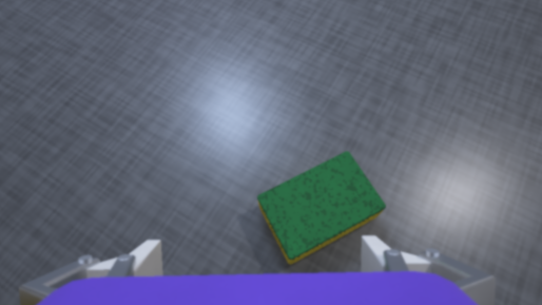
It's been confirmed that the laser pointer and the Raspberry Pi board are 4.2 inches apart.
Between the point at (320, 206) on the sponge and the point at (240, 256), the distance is 3.5 inches.
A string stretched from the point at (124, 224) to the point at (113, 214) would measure 0.7 inches.
